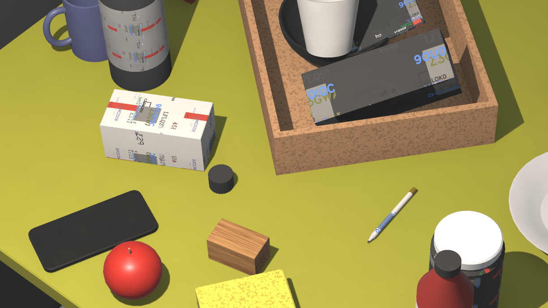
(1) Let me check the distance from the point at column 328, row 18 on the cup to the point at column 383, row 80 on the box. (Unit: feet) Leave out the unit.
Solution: 0.4
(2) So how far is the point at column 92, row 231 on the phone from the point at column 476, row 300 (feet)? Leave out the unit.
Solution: 1.7
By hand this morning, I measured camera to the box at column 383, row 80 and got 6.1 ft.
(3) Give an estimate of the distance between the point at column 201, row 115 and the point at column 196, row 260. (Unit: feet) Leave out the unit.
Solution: 0.6
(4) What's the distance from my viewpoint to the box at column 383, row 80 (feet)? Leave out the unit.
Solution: 6.1
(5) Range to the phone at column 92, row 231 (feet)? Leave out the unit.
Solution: 6
